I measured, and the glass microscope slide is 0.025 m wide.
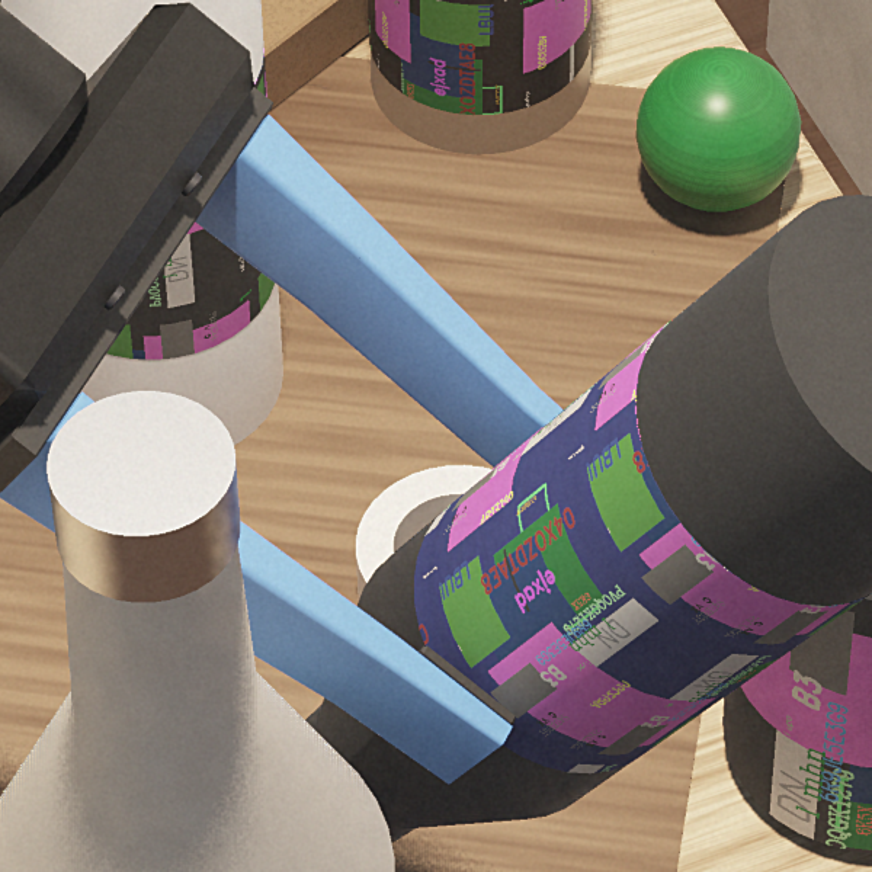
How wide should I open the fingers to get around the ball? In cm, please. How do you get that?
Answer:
Depth: about 109.1 cm
Edges: (637, 129), (800, 129)
Size in pixels = 800 - 637 = 163 px
Focal length: about 4230 px
True size = depth * size in pixels / focal length = 109.1 * 163 / 4230 = 4.2 cm
